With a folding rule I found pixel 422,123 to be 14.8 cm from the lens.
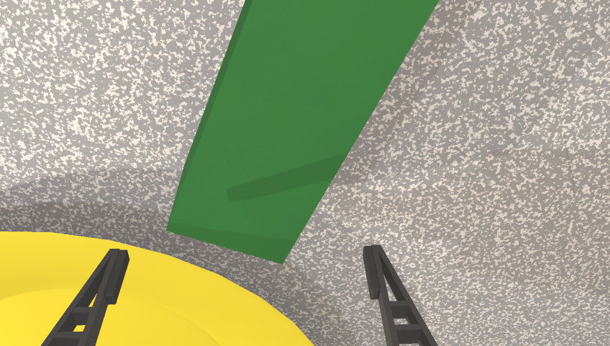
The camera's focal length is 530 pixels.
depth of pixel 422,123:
14.8 cm
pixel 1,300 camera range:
18.8 cm
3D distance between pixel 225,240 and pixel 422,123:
6.2 cm
